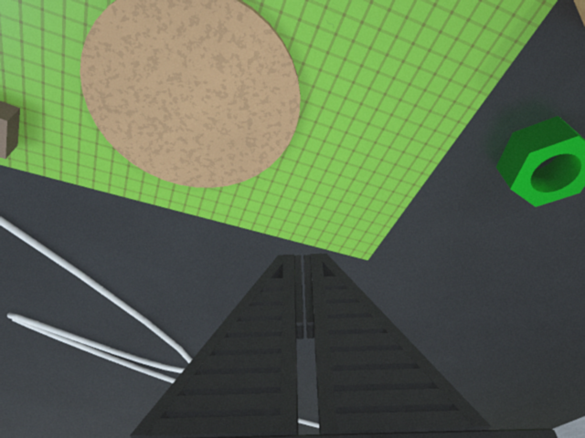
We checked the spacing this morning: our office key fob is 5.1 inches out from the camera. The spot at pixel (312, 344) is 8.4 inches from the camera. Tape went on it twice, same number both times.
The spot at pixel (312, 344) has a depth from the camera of 8.4 inches.
